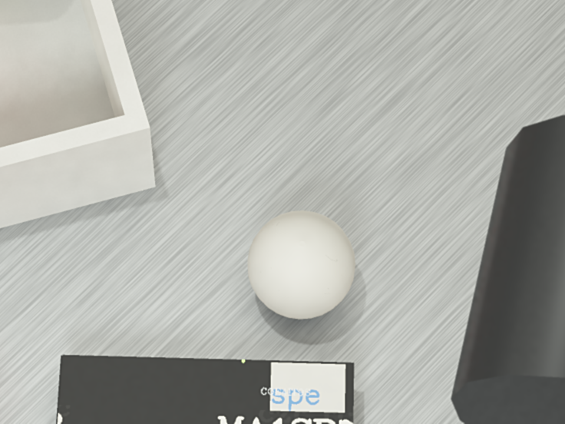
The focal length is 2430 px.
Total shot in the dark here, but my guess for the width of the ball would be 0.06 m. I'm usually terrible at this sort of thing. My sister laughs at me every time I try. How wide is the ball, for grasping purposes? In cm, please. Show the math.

Distance ≈ 126.1 cm
Endpoints: (263, 302), (339, 226)
Span in pixels = √((339 - 263)² + (302 - 226)²) = 107 px
Physical span = distance · span in pixels / focal length = 126.1 · 107 / 2430 = 5.6 cm
